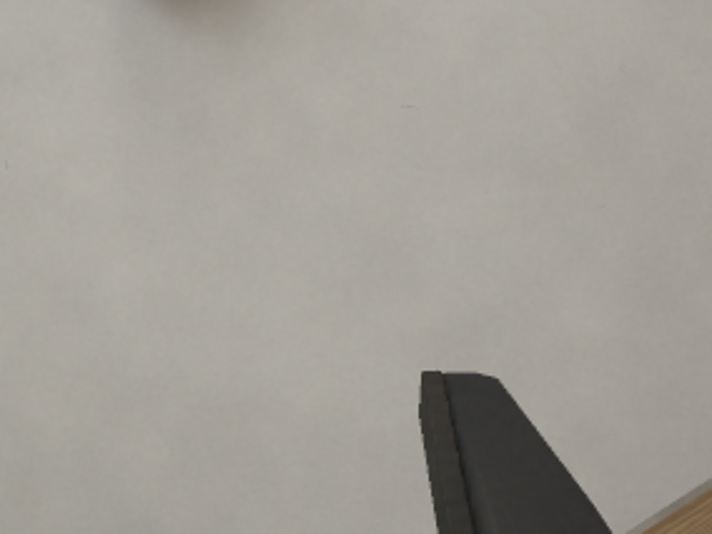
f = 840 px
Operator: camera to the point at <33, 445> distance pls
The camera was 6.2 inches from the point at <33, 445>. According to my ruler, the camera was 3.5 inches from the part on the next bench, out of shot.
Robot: 6.2 inches
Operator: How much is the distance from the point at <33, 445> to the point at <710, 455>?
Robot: ~4.6 inches
